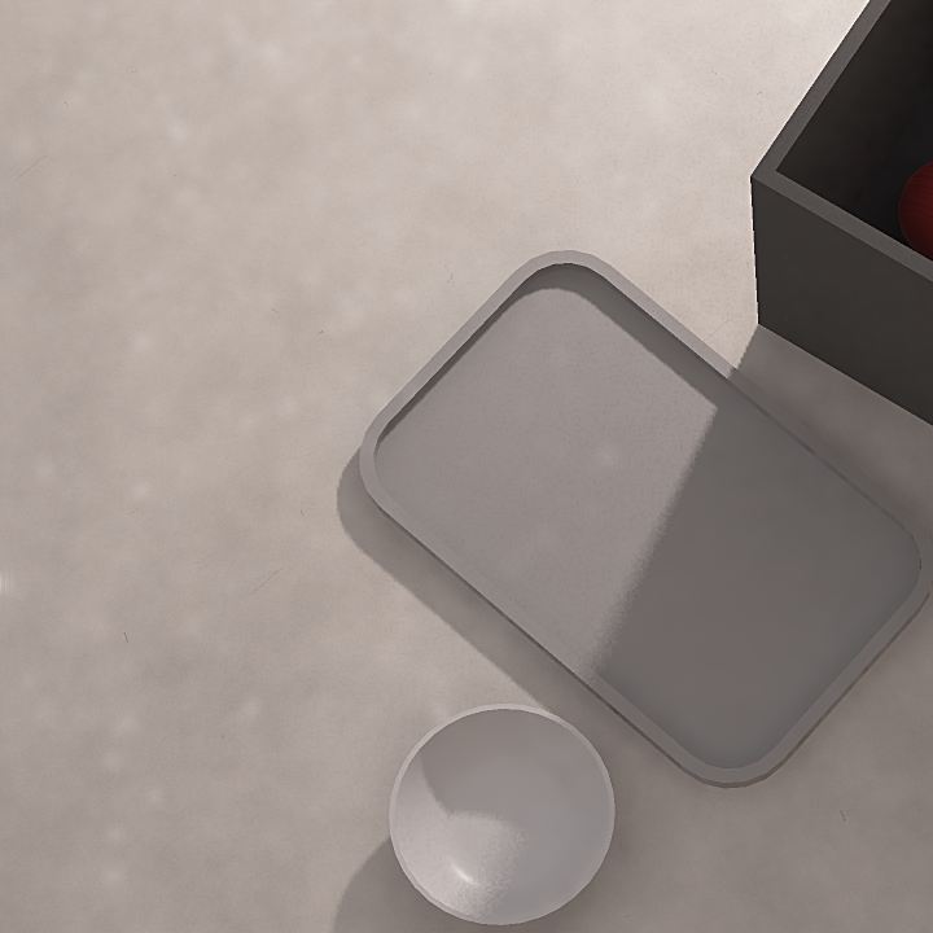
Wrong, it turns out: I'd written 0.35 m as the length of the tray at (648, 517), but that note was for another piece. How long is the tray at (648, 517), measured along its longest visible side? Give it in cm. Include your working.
Distance: about 203.9 cm
Edges: (447, 342), (850, 687)
Apparent size = sqrt((850 - 447)^2 + (687 - 342)^2) = 531 px
Focal length: about 3640 px
Actual size = distance * apparent size / focal length = 203.9 * 531 / 3640 = 29.7 cm
